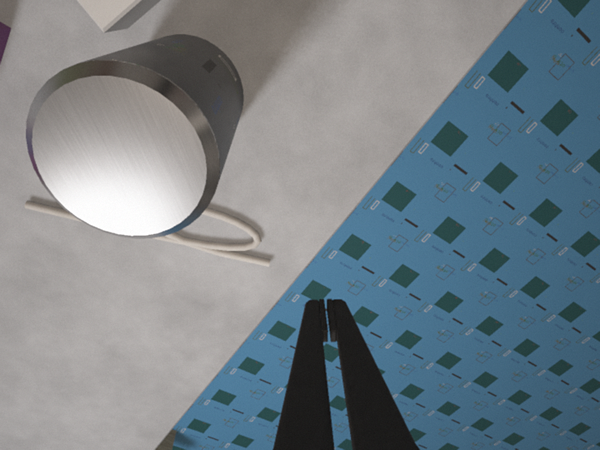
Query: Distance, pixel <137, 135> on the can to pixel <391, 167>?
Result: 1.03 metres.
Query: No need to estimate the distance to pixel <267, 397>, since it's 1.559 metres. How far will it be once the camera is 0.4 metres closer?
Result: 1.159 metres.
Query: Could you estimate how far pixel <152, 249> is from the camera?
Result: 0.298 metres.
